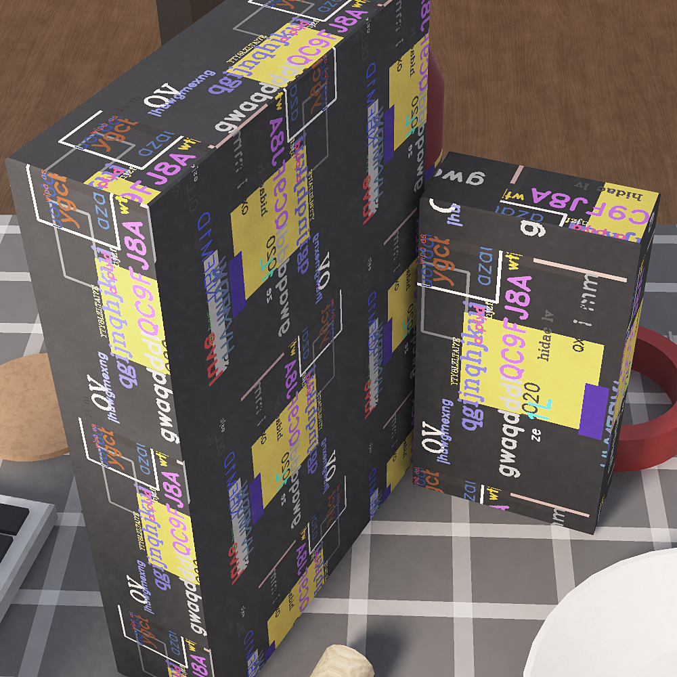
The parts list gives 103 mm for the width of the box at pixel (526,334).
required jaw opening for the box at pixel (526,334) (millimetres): 103
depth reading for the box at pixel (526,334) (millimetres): 600
